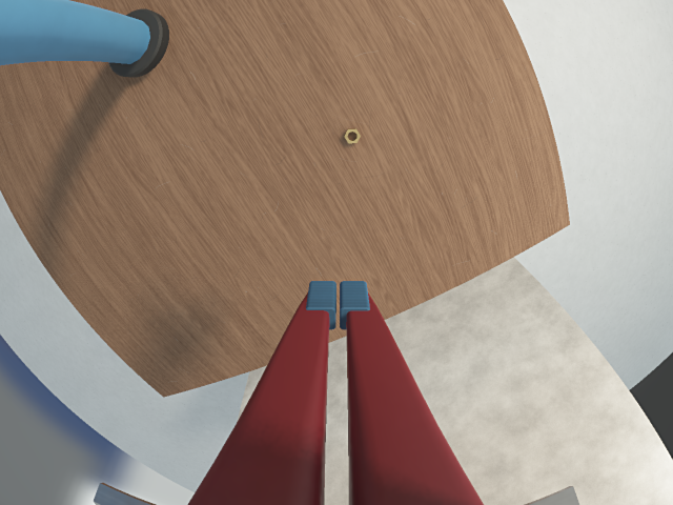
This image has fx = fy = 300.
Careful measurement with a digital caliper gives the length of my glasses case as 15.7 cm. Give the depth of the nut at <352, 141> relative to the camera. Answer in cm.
31.4 cm.
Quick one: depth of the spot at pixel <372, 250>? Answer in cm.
38.5 cm.
